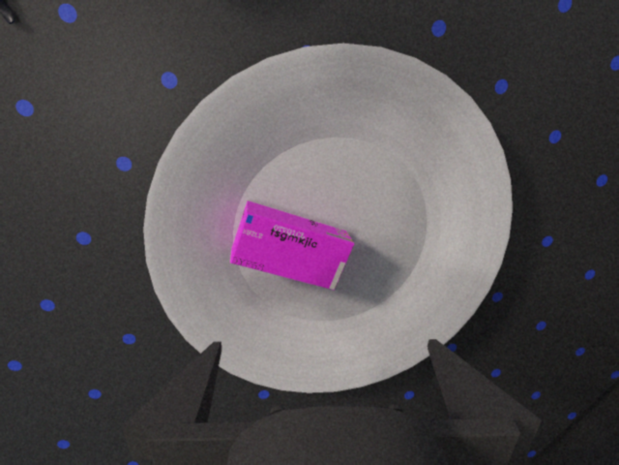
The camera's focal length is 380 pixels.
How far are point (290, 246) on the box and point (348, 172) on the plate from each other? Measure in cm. 5.3
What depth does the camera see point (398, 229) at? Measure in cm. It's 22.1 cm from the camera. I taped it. 22.1
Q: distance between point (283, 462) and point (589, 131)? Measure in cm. 24
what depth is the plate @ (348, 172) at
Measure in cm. 20.4
